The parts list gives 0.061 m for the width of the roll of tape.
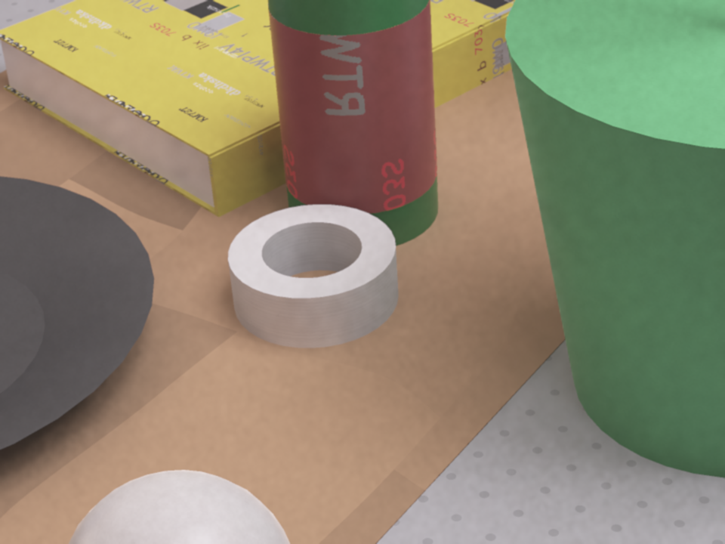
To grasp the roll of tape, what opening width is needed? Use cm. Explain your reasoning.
True span ≈ 6.1 cm (given)
Answer: 6.1 cm
